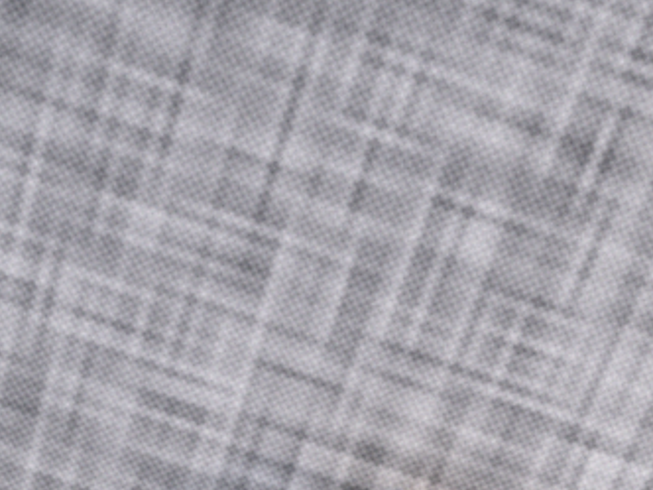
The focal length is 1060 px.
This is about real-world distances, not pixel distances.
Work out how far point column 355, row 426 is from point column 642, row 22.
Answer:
About 12.6 cm
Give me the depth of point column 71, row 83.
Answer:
About 26.7 cm
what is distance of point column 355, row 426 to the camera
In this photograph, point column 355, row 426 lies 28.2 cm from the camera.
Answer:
28.2 cm
